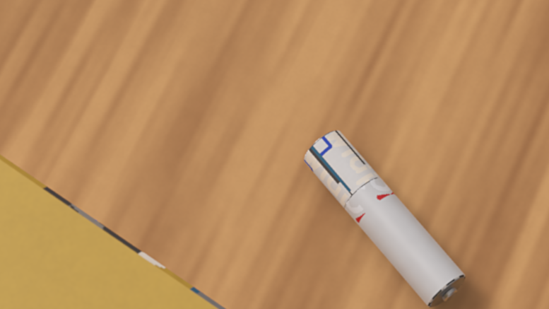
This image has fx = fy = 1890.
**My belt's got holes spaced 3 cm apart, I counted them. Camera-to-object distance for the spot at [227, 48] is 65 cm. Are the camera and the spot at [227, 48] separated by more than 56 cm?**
yep

